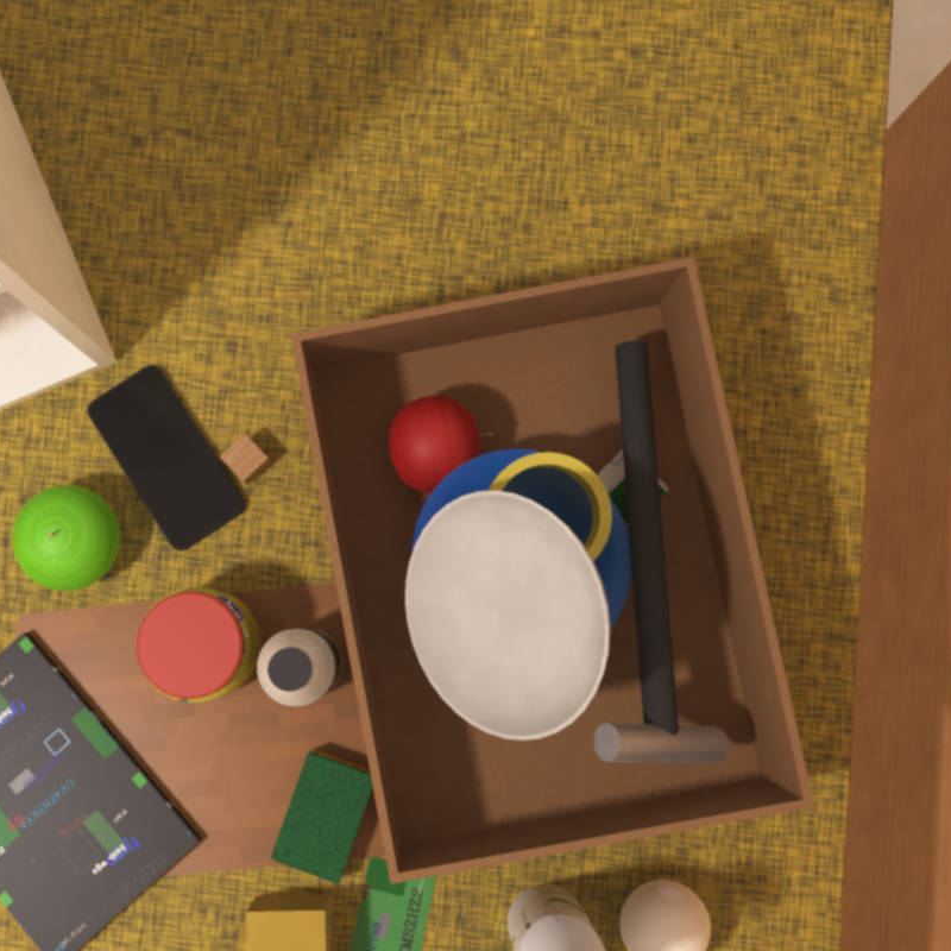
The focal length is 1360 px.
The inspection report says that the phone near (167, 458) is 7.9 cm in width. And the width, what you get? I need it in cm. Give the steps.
Physical span = 7.9 cm (your figure)
No estimate is needed, so the answer is 7.9 cm.
